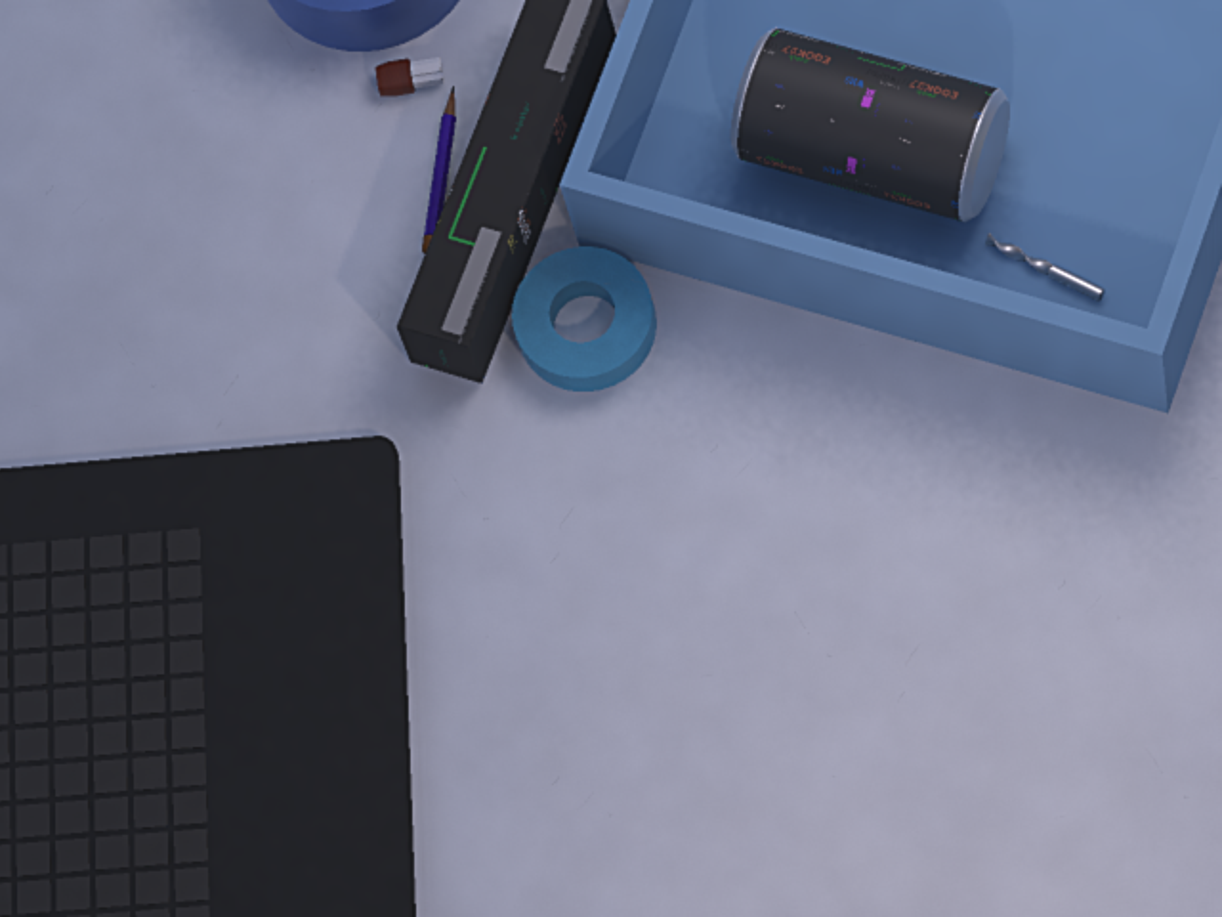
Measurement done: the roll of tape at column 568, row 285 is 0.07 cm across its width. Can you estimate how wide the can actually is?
0.06m
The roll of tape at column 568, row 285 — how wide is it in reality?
That 0.07 cm doesn't fit this picture. I'd estimate 0.07m.
